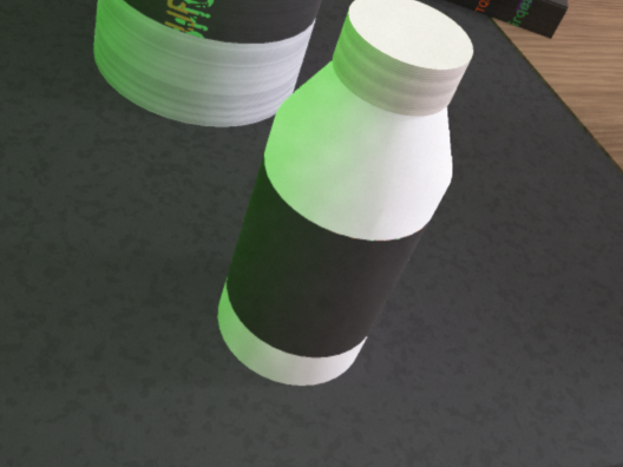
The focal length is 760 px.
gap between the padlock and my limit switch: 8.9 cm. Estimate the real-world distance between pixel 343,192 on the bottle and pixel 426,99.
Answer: 2.9 cm or so.
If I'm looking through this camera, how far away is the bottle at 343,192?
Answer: I'd estimate 17.7 cm.
